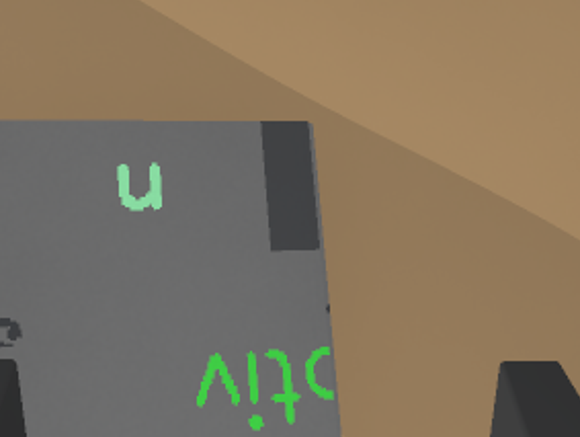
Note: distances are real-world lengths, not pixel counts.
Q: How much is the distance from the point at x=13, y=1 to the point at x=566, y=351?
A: 10.3 centimetres
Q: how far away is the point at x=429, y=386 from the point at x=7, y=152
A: 7.2 centimetres
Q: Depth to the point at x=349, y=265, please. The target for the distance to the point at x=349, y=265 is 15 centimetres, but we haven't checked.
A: 15.8 centimetres
